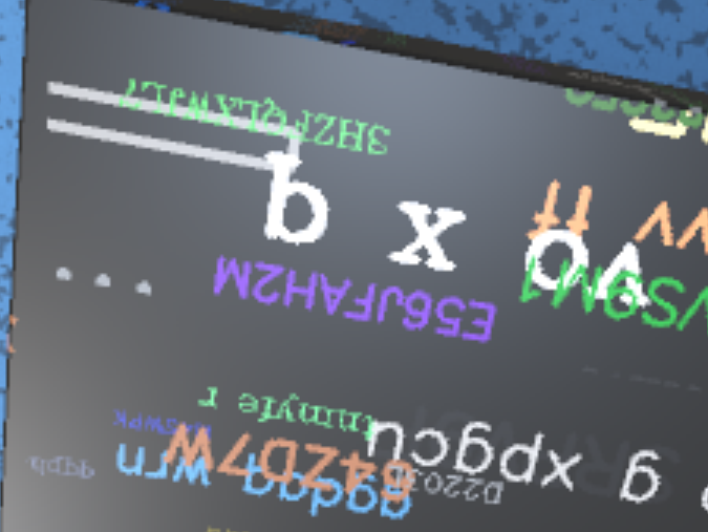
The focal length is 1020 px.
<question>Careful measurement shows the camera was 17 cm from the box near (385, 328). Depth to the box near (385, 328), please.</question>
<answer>17 cm</answer>
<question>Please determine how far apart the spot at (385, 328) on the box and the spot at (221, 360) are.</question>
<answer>2.8 cm</answer>
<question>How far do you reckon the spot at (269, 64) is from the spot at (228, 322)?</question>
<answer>4.3 cm</answer>
